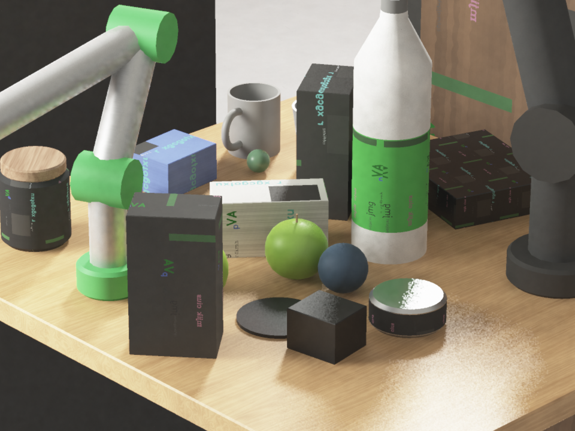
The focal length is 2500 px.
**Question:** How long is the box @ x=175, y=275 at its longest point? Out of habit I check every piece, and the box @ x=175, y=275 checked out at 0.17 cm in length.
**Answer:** I think there's been a mix-up: it looks like 0.17 m, not 0.17 cm.

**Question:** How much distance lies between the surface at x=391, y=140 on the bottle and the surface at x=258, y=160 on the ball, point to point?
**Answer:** 0.33 m

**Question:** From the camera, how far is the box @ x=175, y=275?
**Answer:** 2.64 m

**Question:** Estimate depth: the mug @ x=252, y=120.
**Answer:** 3.15 m

